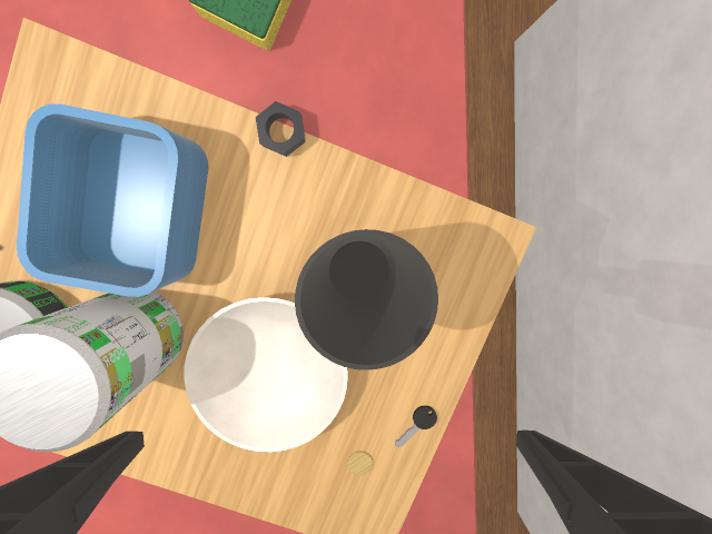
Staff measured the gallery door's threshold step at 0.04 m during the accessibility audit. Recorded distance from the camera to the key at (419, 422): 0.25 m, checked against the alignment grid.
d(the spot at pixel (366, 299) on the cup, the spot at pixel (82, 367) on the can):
0.14 m
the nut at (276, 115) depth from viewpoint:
0.22 m
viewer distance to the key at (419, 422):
0.25 m
